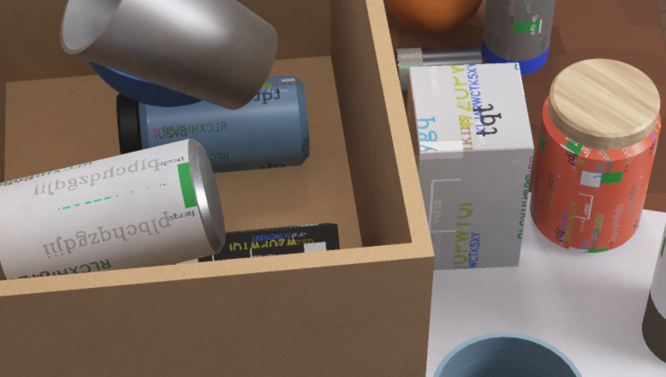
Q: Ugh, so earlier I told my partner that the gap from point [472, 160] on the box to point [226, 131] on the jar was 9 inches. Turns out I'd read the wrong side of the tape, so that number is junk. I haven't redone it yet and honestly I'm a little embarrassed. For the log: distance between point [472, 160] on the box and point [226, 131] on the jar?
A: 7.2 inches
